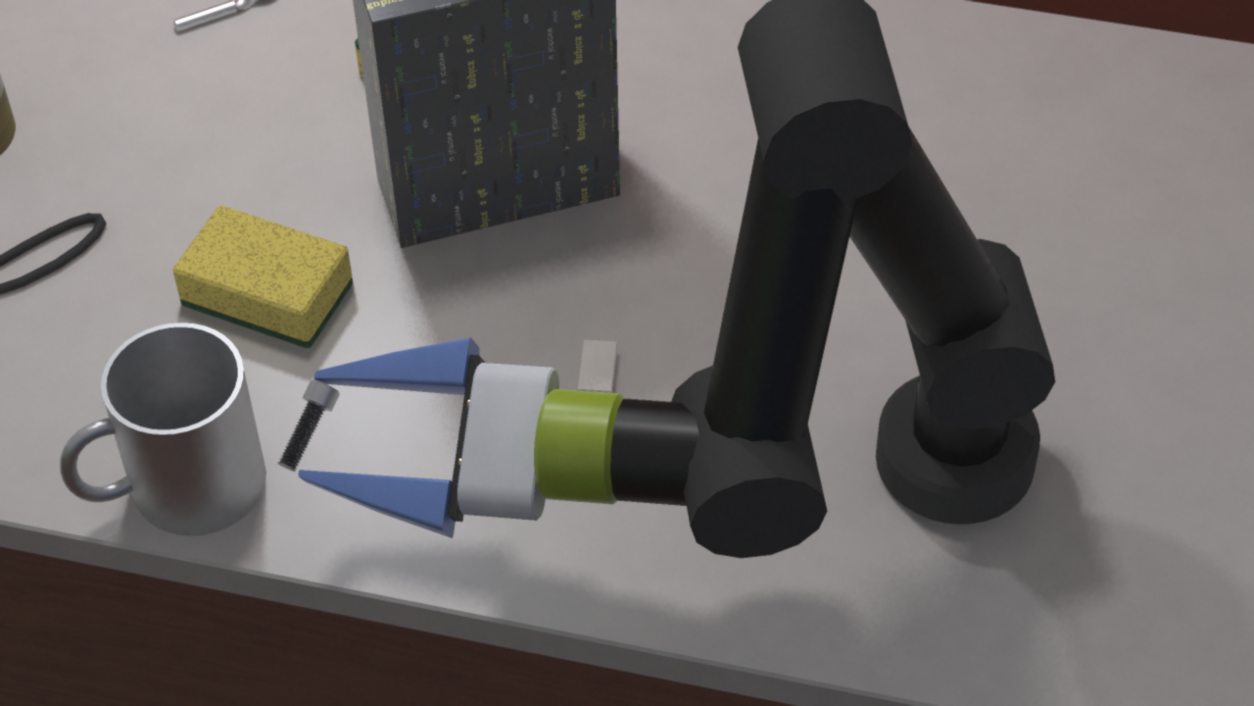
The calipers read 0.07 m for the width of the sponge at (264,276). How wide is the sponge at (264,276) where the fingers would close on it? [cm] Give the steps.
Real size ≈ 7.0 cm (your figure)
Answer: 7.0 cm
